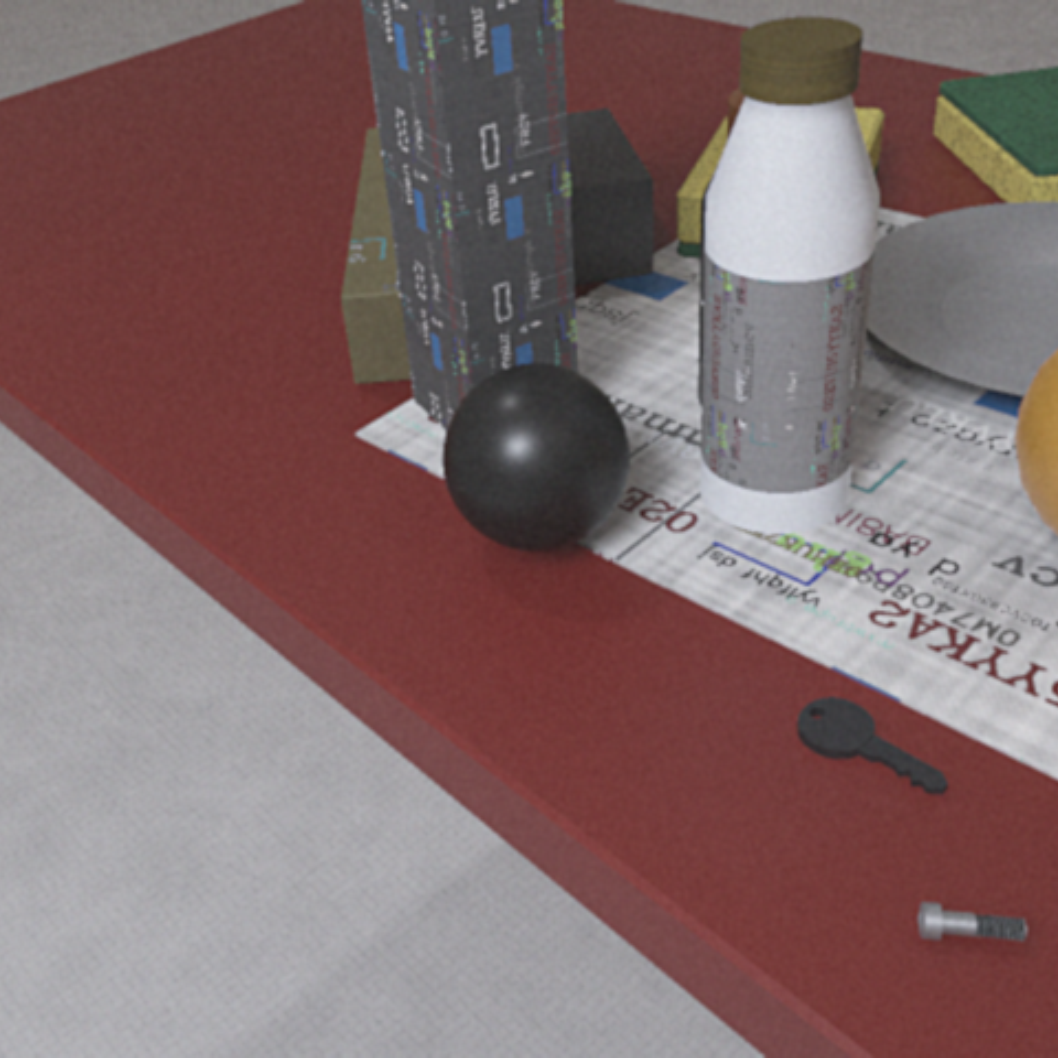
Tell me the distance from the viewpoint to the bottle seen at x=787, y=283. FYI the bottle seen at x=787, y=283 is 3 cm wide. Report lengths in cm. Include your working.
True size ≈ 3.0 cm (as stated)
Edge pixels: (706, 272), (871, 277)
Size in the image = sqrt((871 - 706)^2 + (277 - 272)^2) = 165 px
Focal length ≈ 1320 px
Distance = focal length * true size / size in the image = 1320 * 3.0 / 165 = 24.0 cm
